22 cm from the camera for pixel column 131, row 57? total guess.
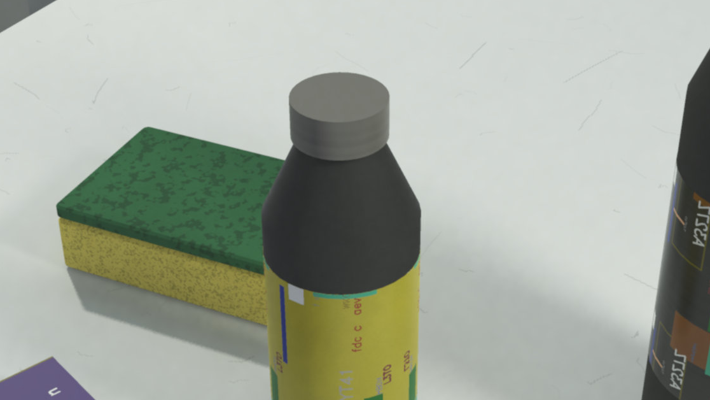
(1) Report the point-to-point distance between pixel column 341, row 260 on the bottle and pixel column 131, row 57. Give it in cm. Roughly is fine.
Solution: 34 cm
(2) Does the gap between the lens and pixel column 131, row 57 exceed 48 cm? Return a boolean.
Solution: true
